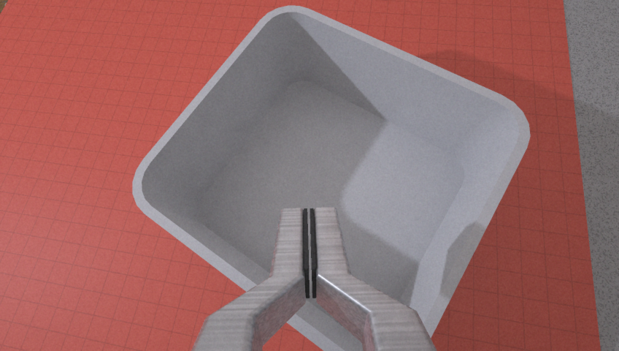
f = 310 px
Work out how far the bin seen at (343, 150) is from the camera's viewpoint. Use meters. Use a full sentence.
The camera sees the bin seen at (343, 150) at a depth of 0.244 m.
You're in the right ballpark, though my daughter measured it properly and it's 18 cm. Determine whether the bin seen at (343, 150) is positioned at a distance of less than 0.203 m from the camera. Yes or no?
Yes
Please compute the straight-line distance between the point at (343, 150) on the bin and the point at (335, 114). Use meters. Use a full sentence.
In the real scene, the point at (343, 150) on the bin and the point at (335, 114) are separated by 0.024 m, point to point.
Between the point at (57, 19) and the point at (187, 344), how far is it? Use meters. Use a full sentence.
Measured point to point, the point at (187, 344) and the point at (57, 19) are 0.257 m apart.
